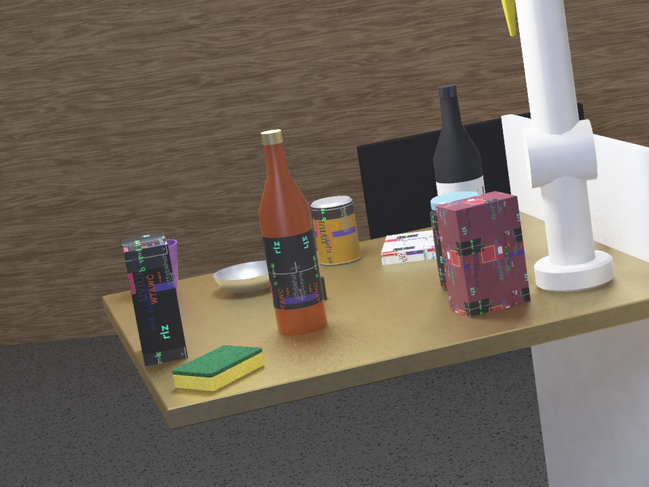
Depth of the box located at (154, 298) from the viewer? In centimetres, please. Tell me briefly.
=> Around 221 centimetres.
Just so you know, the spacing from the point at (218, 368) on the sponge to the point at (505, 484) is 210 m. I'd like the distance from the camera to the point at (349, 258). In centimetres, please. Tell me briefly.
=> Close to 266 centimetres.
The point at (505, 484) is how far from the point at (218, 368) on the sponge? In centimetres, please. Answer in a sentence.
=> About 209 centimetres, going by the photo. Is 210 m a typo?
